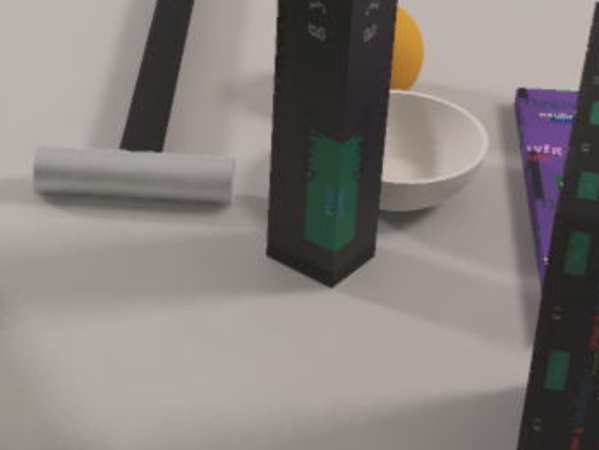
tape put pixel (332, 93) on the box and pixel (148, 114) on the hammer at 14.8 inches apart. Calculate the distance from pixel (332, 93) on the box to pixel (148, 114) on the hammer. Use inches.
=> 14.8 inches
